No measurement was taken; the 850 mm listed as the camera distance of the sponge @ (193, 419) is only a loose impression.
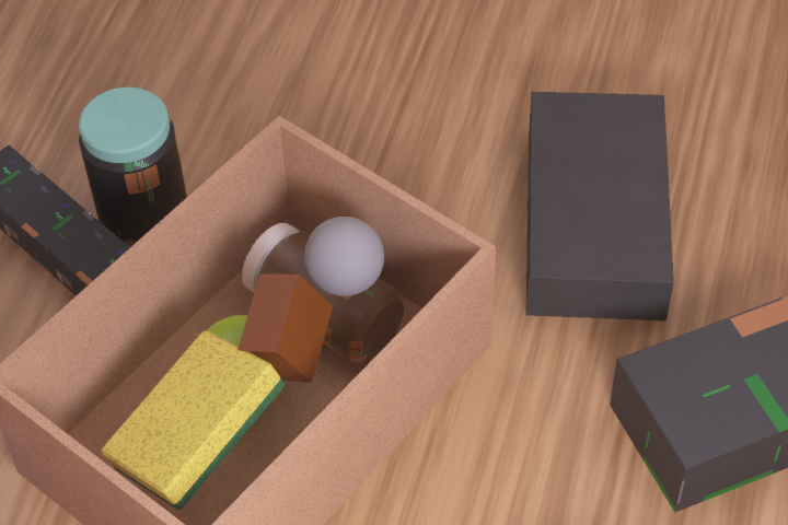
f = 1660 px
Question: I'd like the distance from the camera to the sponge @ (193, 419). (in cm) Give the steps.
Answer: Real size: about 11.3 cm
Endpoints: (138, 483), (246, 352)
Apparent size = sqrt((246 - 138)^2 + (483 - 352)^2) = 170 px
Distance = focal length * real size / apparent size = 1660 * 11.3 / 170 = 110.3 cm
